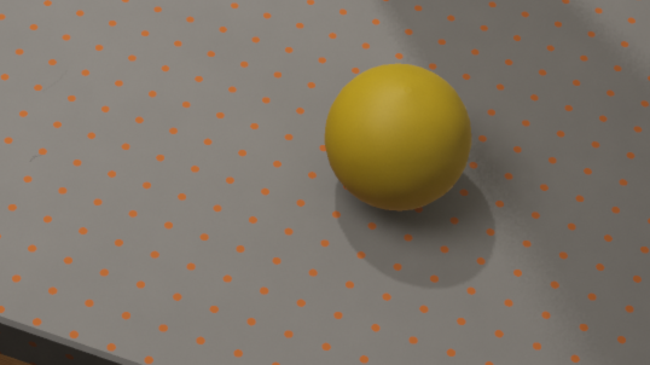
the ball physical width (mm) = 65
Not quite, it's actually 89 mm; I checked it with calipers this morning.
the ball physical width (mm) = 89
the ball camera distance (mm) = 1121
